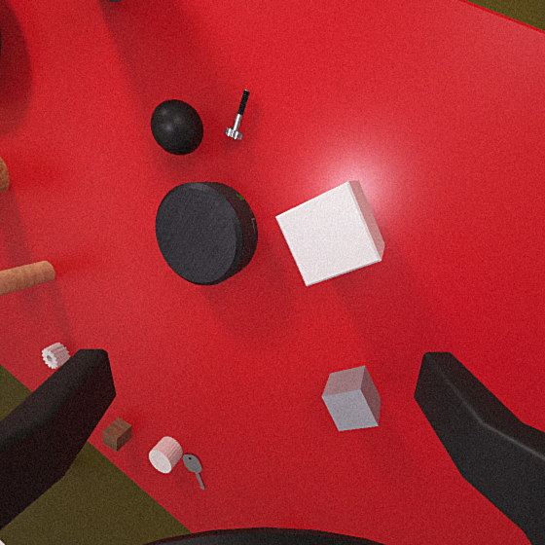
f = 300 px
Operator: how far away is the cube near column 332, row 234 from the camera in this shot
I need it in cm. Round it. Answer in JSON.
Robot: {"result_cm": 19}
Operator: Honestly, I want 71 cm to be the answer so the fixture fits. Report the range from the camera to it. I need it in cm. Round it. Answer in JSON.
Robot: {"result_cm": 19}
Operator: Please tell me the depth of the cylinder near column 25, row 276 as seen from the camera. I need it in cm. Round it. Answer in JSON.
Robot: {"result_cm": 35}
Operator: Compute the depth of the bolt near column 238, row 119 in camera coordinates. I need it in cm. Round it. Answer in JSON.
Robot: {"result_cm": 23}
